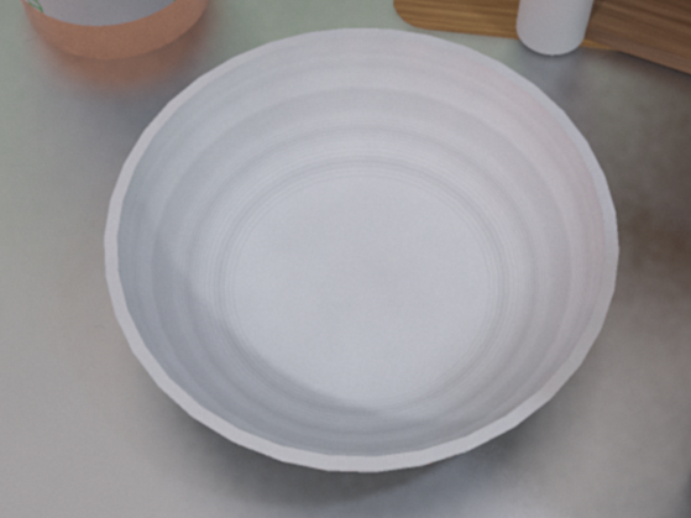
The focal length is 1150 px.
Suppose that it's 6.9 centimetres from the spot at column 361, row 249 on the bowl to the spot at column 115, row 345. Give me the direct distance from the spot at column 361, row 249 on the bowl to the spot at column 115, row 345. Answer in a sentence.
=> It comes to 6.9 centimetres.
